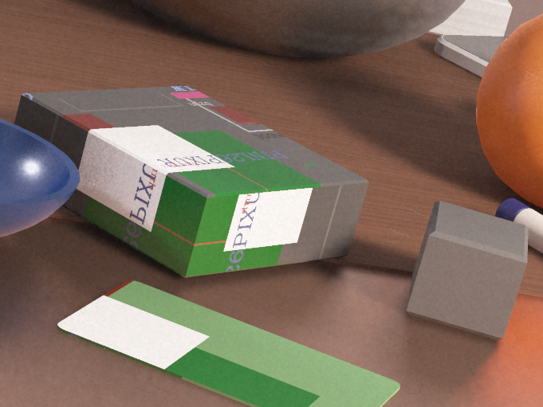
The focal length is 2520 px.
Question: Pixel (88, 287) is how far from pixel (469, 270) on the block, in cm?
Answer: 12

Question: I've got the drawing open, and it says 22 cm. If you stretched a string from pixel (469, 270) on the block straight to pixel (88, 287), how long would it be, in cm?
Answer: 22

